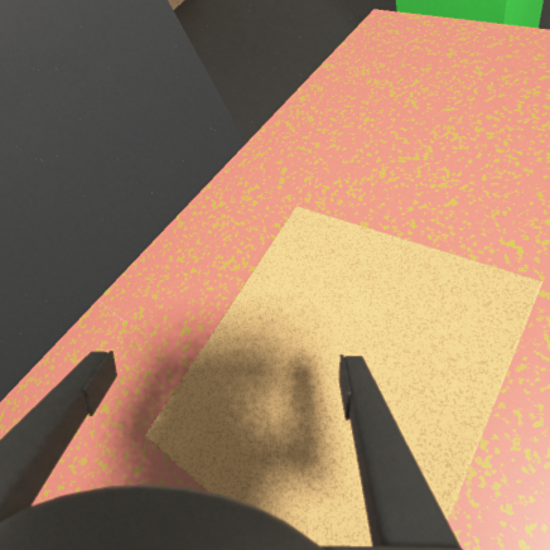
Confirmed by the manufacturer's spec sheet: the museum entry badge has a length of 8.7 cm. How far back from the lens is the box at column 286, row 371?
17.5 cm
